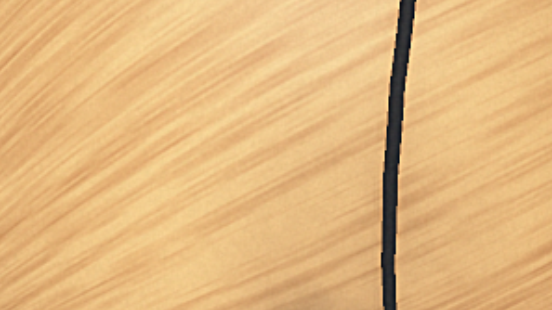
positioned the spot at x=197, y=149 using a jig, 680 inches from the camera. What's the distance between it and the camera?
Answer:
About 7 inches, going by the photo. Is 680 inches a typo?
